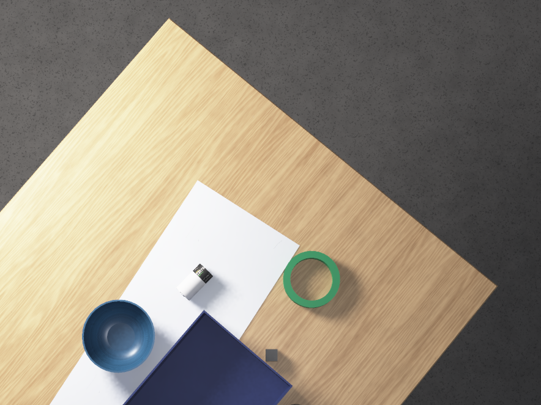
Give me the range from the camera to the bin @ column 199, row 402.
~7.6 ft

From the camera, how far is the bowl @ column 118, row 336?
~7.6 ft

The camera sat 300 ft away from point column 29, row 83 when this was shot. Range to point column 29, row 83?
300 ft can't be right. It looks like about 11 ft.

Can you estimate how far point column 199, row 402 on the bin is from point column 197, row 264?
~0.8 ft

